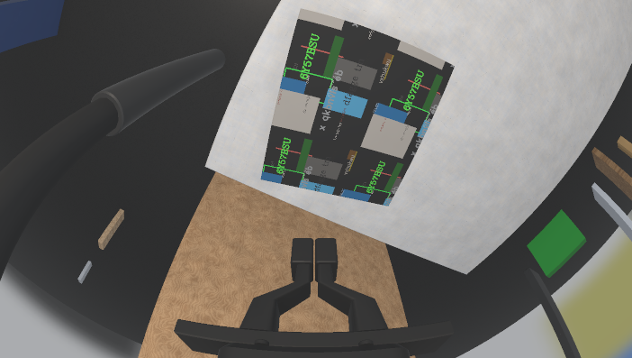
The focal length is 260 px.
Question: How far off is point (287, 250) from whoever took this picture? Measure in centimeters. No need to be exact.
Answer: 80 cm

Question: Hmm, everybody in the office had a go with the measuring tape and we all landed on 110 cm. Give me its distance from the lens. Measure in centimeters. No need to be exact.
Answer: 110 cm

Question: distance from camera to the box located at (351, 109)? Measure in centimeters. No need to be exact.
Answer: 44 cm

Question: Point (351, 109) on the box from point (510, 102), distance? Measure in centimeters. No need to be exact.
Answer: 46 cm

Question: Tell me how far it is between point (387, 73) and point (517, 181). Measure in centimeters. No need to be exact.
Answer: 62 cm

